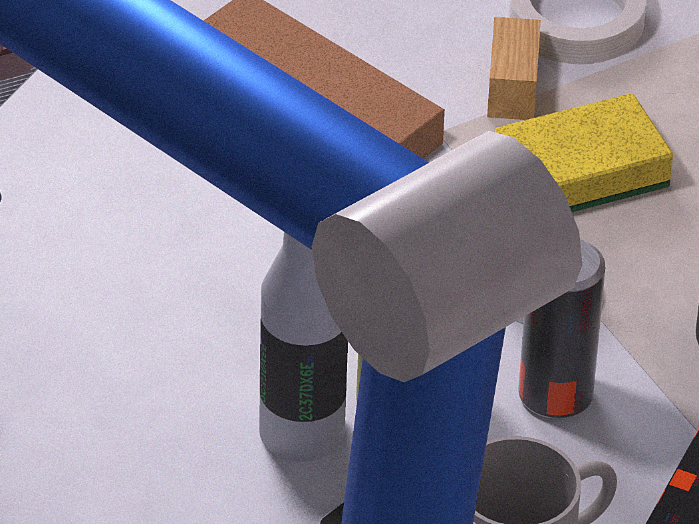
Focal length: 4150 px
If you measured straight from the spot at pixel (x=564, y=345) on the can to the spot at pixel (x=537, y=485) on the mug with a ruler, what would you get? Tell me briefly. roughly 0.11 meters
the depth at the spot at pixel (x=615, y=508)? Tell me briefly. Roughly 2.86 meters from the viewpoint.
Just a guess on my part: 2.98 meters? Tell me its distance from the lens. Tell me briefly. Looks like 2.86 meters.
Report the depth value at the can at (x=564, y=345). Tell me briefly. 2.86 meters.
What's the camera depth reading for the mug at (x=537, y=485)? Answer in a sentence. It's roughly 2.81 meters from the lens.
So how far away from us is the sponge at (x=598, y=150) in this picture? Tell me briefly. About 3.07 meters from the camera.
